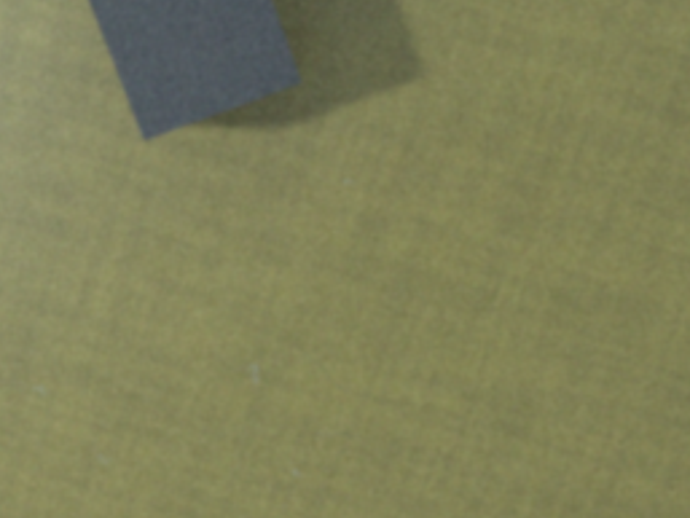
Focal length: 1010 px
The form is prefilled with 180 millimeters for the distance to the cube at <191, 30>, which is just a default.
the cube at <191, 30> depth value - 217 millimeters.
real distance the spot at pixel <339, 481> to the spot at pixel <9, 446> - 92 millimeters.
